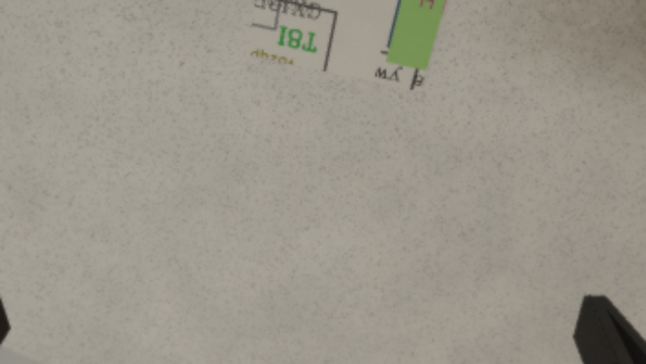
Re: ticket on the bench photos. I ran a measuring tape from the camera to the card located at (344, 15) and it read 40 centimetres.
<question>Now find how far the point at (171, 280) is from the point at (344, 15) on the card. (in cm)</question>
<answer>It comes to 22.9 centimetres.</answer>
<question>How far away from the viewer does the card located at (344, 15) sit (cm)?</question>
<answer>Depth: 40 centimetres.</answer>
